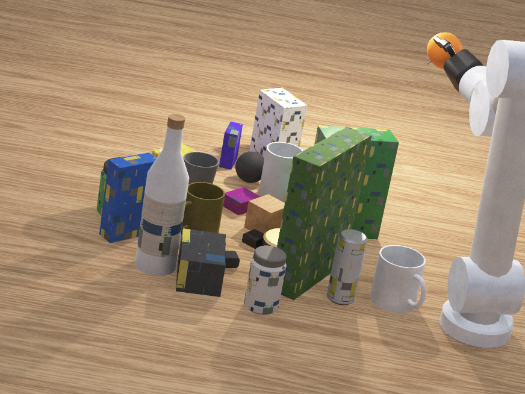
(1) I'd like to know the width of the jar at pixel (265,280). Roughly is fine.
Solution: About 6 cm.
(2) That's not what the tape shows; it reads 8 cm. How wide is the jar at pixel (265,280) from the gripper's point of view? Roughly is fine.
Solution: 8 cm.
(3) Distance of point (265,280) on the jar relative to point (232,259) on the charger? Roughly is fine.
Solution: About 23 cm.
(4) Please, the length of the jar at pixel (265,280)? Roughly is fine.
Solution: About 16 cm.
